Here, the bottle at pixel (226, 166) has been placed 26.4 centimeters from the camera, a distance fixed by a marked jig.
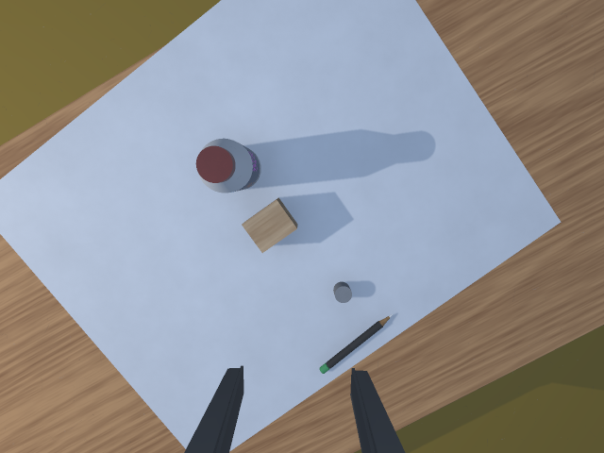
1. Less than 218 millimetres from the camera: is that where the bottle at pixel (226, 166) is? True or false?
False.
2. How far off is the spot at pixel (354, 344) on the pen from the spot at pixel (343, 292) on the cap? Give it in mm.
Around 62 millimetres.
